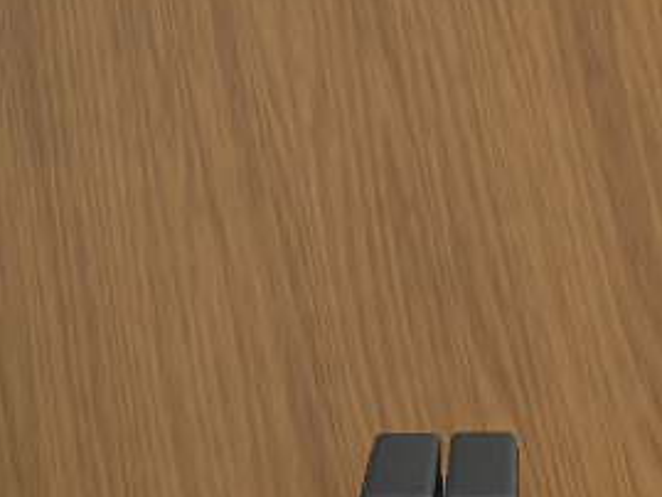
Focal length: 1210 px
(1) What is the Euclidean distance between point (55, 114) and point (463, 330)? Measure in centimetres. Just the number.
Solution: 13
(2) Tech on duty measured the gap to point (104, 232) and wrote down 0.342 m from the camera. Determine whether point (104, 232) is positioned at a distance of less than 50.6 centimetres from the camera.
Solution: yes
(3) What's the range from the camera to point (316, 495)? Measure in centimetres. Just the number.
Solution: 31.6
